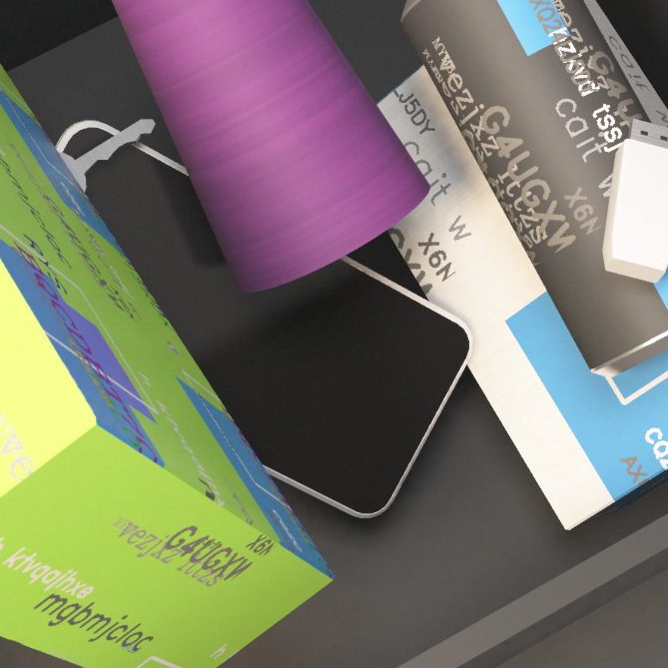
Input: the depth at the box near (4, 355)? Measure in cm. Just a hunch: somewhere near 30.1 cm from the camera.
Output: 35.7 cm
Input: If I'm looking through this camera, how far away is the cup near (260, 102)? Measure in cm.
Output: 51.4 cm
